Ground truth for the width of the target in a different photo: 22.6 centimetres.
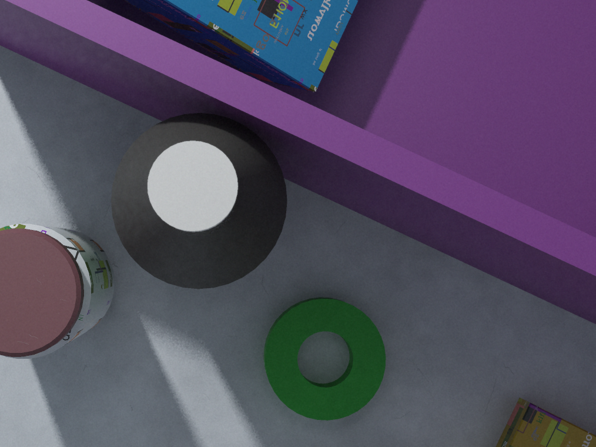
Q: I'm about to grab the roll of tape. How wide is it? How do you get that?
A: Distance: about 65.8 cm
Edges: (271, 385), (378, 331)
Apparent span = sqrt((378 - 271)^2 + (385 - 331)^2) = 120 px
Focal length: about 1150 px
True span = distance * apparent span / focal length = 65.8 * 120 / 1150 = 6.9 cm
